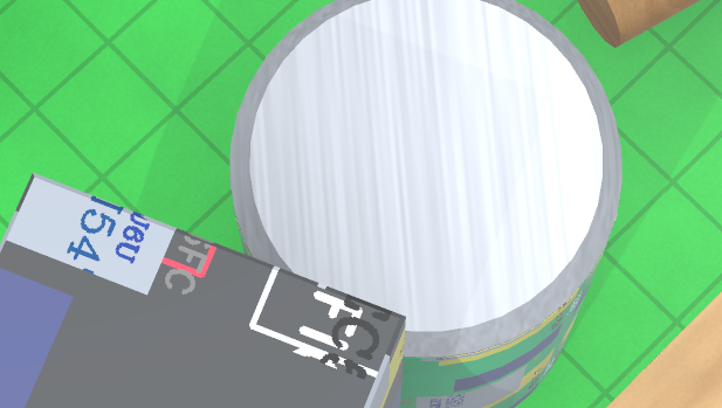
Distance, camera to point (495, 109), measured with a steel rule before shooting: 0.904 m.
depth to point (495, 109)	0.904 m
